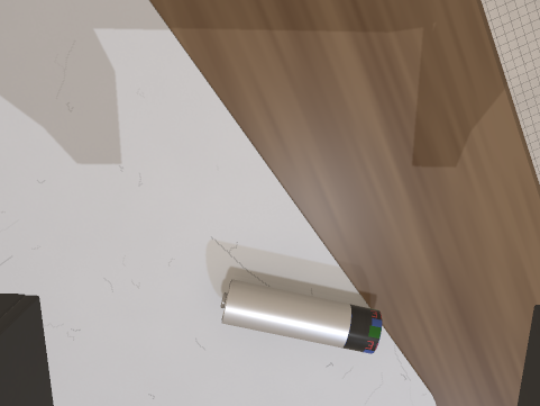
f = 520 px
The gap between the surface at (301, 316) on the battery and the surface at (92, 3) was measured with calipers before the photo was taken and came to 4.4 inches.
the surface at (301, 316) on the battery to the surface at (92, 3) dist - 4.4 inches.
